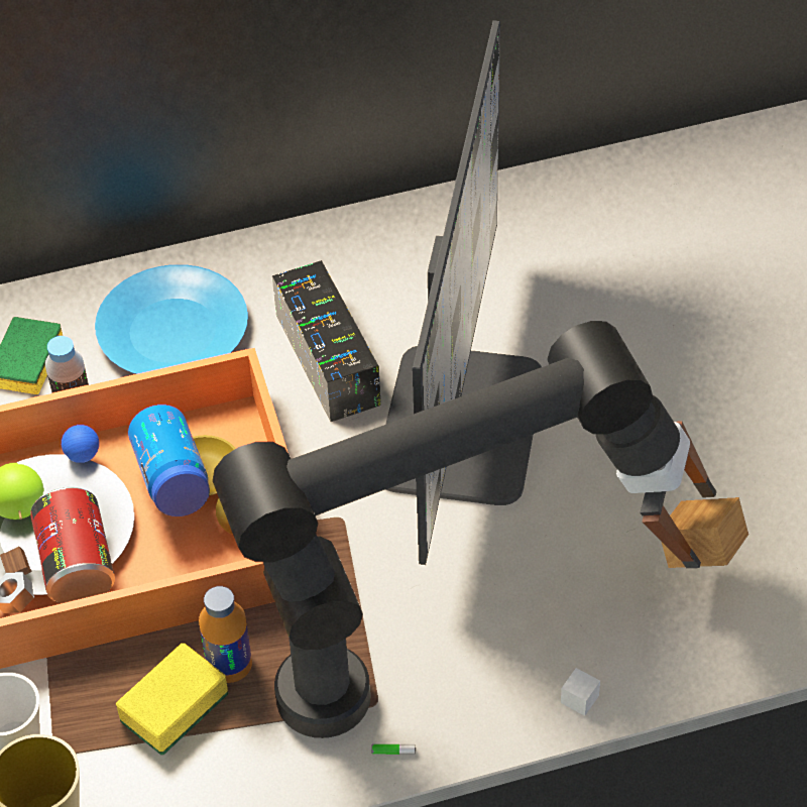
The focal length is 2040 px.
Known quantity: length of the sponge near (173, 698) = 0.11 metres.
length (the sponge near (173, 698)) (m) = 0.11
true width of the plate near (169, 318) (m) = 0.19
